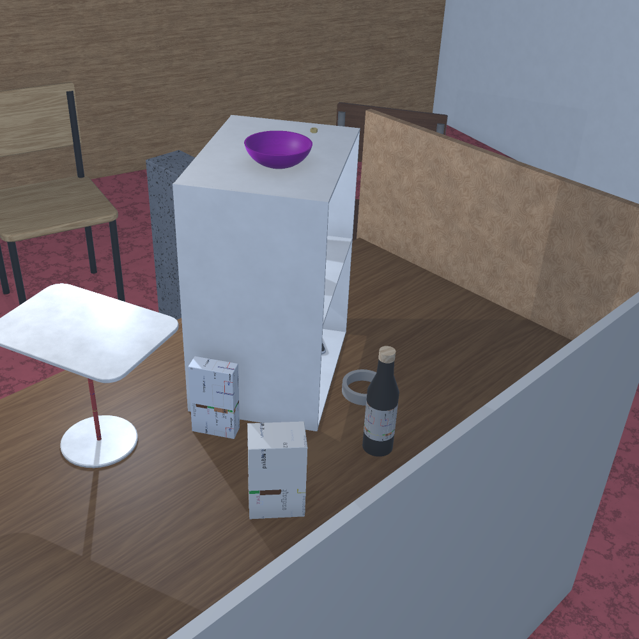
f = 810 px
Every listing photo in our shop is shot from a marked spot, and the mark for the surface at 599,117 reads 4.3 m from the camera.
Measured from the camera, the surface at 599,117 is 4.3 m away.
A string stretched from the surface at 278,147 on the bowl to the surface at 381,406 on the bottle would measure 0.5 m.
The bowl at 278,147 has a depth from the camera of 1.5 m.
